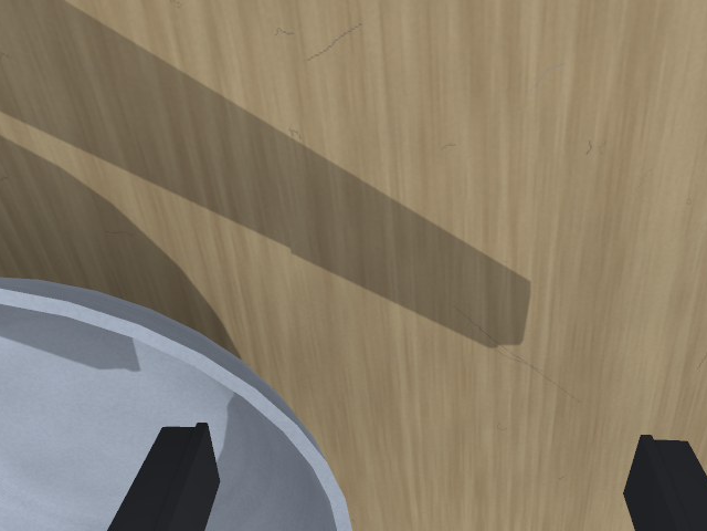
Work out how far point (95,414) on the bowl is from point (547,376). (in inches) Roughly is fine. about 4 inches
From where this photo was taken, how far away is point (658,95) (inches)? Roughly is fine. about 4 inches
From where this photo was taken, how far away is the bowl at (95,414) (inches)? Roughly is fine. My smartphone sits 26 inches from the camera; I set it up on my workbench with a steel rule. about 6 inches
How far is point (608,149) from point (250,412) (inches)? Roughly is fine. about 4 inches
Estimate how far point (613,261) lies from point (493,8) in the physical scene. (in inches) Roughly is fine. about 2 inches
